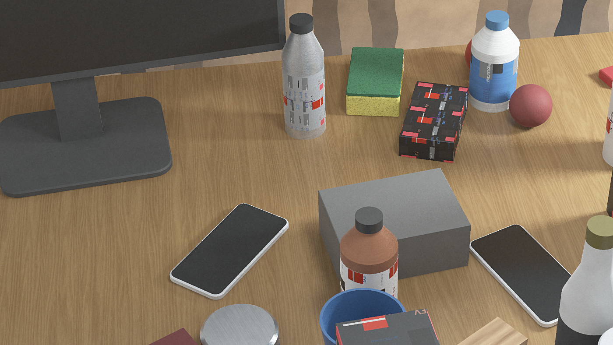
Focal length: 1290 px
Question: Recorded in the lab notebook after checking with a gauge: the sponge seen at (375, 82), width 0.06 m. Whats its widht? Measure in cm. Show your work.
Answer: True size ≈ 6.0 cm (your figure)
There's nothing to calculate: the width is 6.0 cm.
